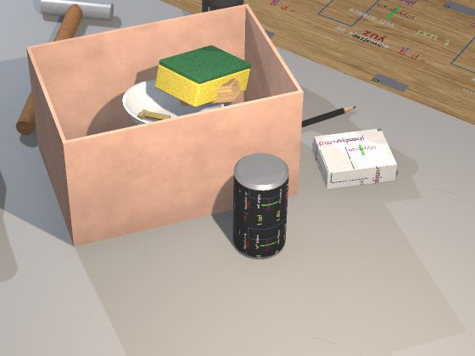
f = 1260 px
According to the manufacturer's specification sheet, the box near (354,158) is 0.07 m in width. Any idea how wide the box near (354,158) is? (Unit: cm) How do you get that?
True size = 7.0 cm (your figure)
No estimate is needed, so the answer is 7.0 cm.
